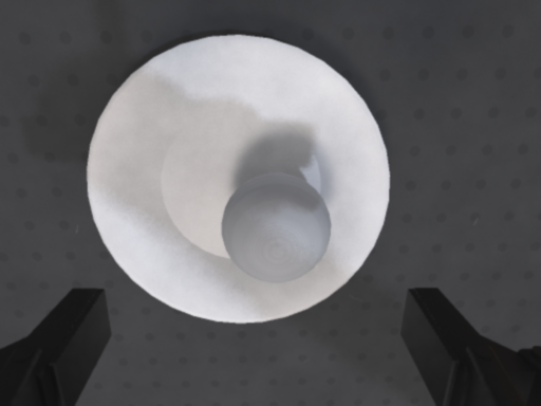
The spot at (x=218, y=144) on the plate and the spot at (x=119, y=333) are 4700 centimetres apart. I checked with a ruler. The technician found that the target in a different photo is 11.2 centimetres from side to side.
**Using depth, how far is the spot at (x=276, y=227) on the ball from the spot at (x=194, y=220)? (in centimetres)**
8.9 centimetres

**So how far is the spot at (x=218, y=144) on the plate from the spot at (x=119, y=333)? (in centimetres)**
It looks closer to 17.5 centimetres, so I'd double-check that 4700 centimetres.

